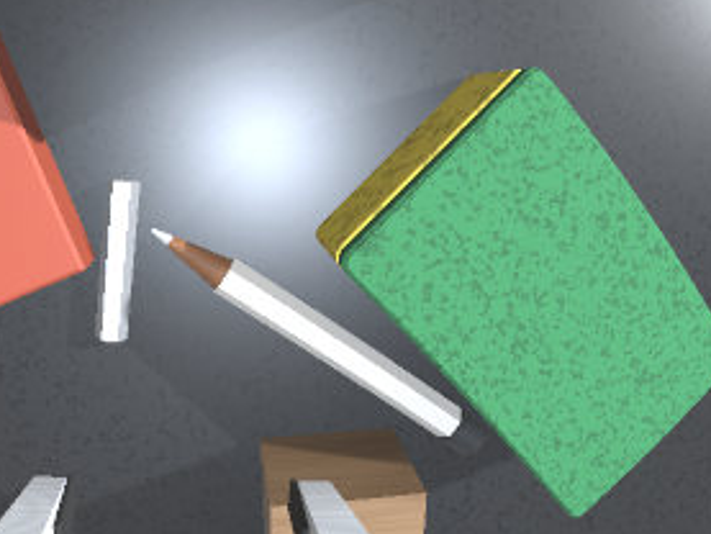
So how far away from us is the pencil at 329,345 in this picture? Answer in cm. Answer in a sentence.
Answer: I'd say 18.1 centimetres.
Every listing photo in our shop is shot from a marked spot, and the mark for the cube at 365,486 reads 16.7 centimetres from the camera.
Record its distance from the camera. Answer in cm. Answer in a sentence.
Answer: The depth is 16.7 centimetres.
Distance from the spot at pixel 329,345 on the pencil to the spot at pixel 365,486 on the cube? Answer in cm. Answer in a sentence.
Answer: It comes to 3.6 centimetres.
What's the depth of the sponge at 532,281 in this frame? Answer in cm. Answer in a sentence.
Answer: That's 15.6 centimetres.
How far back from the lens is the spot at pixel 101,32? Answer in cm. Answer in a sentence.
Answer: It's 16.3 centimetres away.
